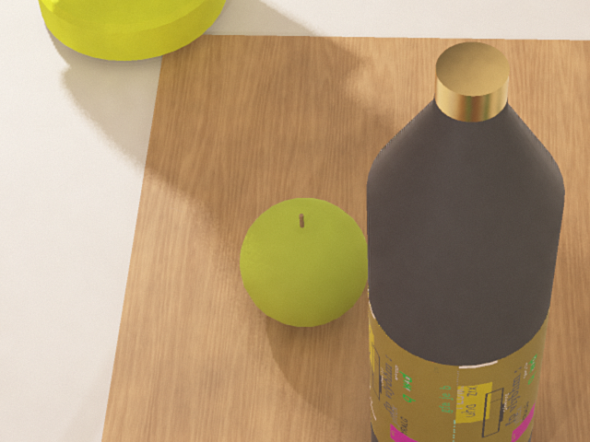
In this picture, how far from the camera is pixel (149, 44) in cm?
I'd estimate 106.7 cm.
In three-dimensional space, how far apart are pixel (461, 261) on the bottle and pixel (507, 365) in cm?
Somewhere around 9.2 cm.
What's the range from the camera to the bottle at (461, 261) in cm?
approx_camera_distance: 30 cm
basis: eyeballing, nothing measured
Its depth is about 67.7 cm.
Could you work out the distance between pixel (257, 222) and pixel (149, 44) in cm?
It comes to 20.7 cm.
